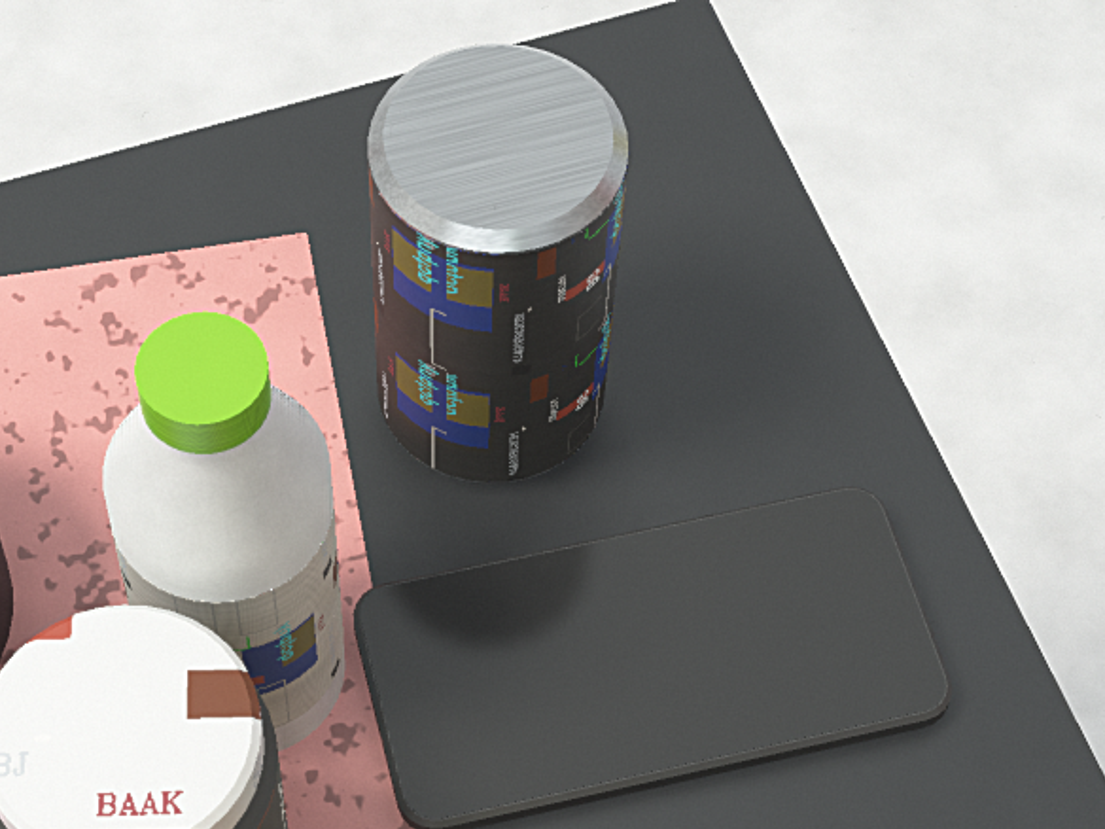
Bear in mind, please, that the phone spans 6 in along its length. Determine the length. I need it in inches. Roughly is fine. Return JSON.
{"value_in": 6}

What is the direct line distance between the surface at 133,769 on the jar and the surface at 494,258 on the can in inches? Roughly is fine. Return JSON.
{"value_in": 6}

